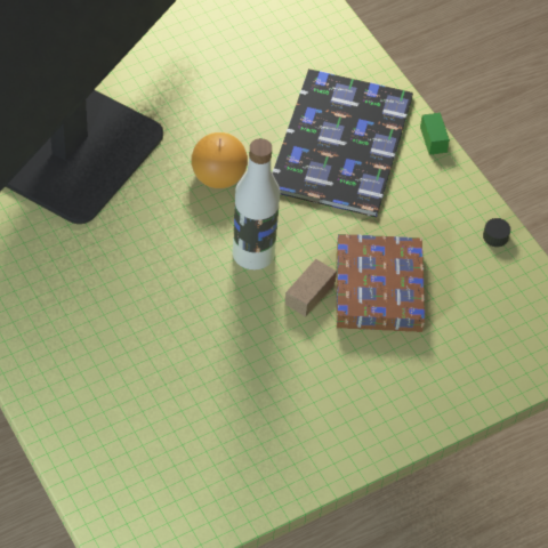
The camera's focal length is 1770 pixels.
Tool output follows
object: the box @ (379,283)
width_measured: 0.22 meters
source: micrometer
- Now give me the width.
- 0.22 meters.
